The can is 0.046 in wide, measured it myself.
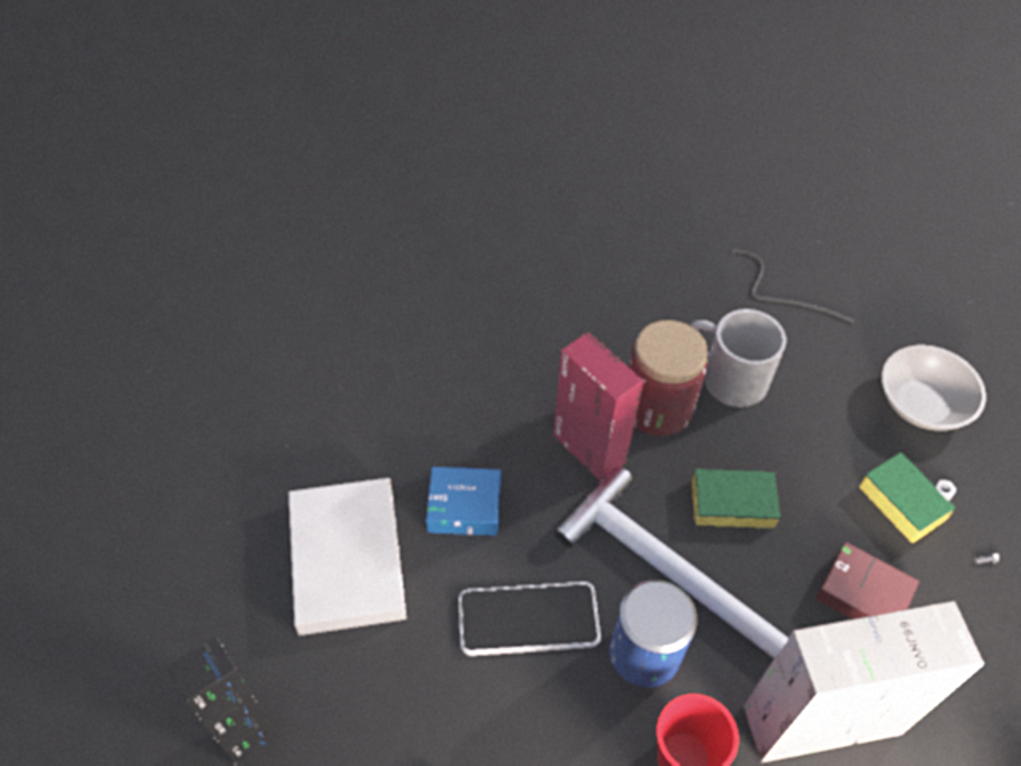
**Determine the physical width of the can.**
About 2.7 in, going by the photo. Is 0.046 in a typo?

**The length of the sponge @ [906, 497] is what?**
approximately 3.5 in

